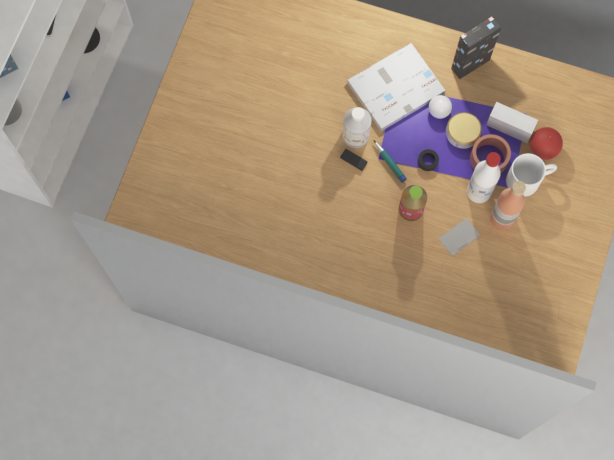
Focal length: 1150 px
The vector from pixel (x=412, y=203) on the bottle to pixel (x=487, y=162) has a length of 0.21 meters.
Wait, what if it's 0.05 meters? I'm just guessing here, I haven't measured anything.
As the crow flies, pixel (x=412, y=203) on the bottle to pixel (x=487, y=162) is 0.21 meters.
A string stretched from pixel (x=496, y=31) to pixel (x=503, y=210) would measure 0.43 meters.
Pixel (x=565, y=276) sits 2.73 meters from the camera.
